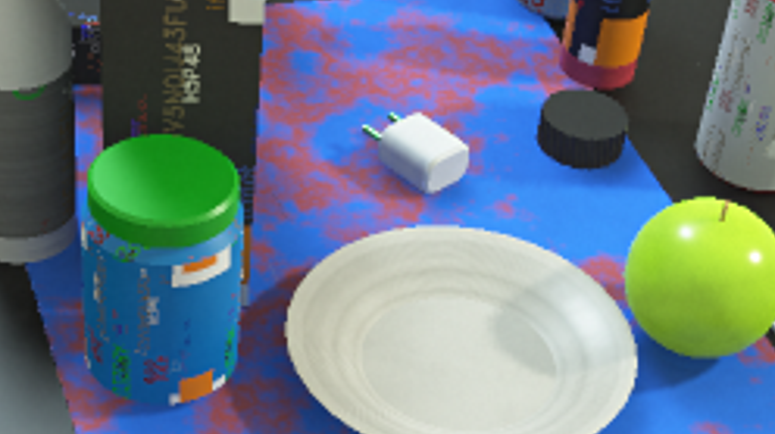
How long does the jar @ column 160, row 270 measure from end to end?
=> Approx. 11.7 cm
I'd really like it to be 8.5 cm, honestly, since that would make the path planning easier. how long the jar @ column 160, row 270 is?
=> Approx. 11.7 cm
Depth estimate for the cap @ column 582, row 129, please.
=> Approx. 95.4 cm
